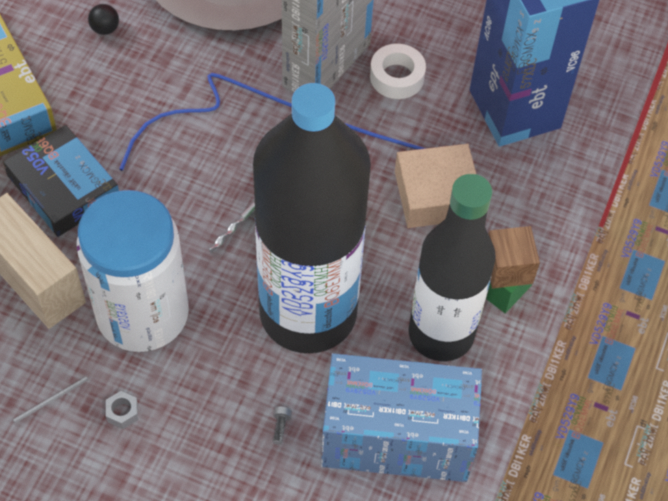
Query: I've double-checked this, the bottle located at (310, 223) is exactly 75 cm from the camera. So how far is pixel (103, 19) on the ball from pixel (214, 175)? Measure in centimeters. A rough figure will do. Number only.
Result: 15
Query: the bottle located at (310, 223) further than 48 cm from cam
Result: Yes
